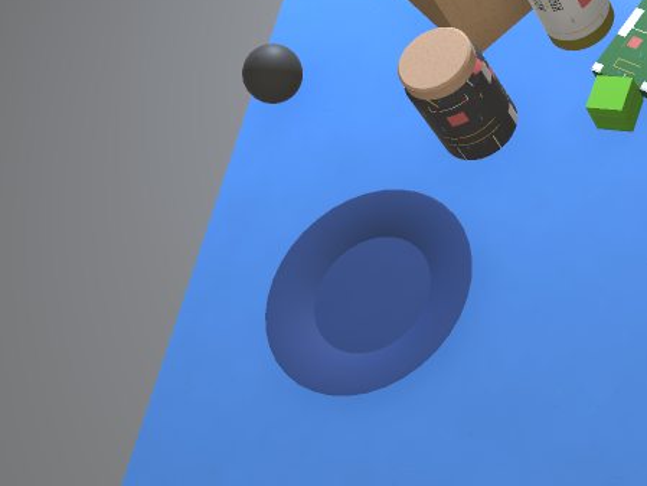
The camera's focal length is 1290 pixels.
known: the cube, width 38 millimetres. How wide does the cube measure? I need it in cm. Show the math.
Physical size ~ 3.8 cm (given)
Answer: 3.8 cm
